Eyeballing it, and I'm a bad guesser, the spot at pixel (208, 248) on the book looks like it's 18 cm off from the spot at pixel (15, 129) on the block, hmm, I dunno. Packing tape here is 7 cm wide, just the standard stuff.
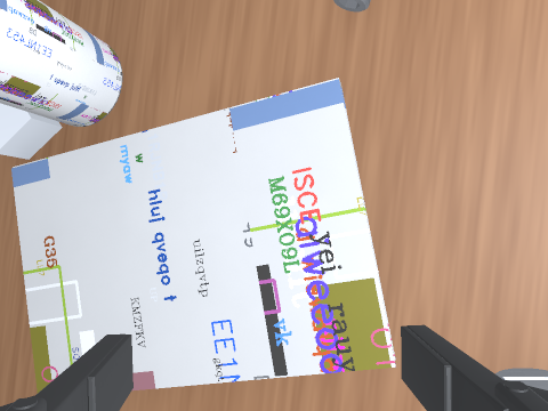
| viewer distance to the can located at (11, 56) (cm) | 18 |
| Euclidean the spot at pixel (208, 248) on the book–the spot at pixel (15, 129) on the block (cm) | 13 |
